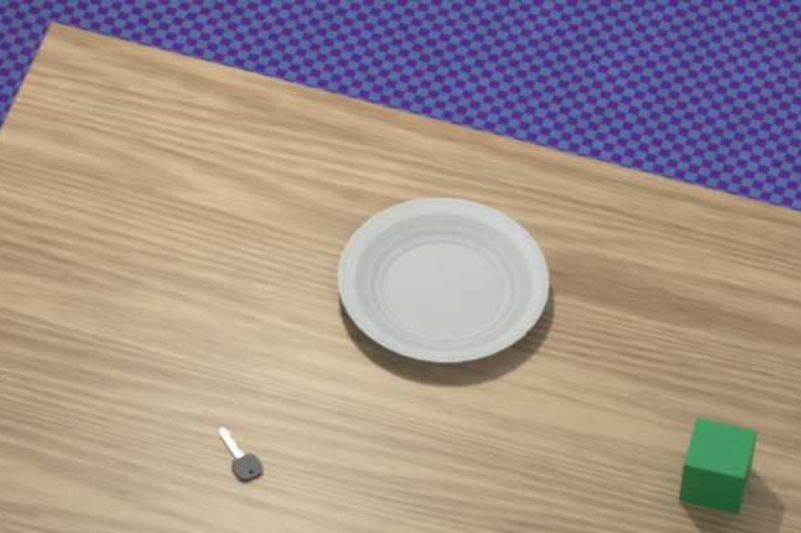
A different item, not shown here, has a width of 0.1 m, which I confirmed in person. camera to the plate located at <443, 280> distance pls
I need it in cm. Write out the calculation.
Physical size ≈ 17.3 cm
Edge pixels: (338, 280), (548, 280)
Apparent size = 548 - 338 = 210 px
Focal length ≈ 4410 px
Depth = focal length · physical size / apparent size = 4410 · 17.3 / 210 = 363.3 cm
